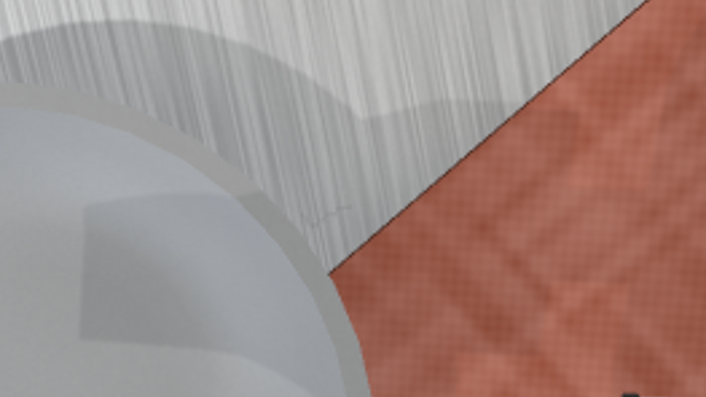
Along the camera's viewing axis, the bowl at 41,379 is 15.5 cm out.
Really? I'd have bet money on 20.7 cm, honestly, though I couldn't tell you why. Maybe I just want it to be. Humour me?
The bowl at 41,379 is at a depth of 15.5 cm.
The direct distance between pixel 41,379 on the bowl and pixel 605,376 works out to 7.8 cm.
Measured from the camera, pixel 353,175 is 15.5 cm away.
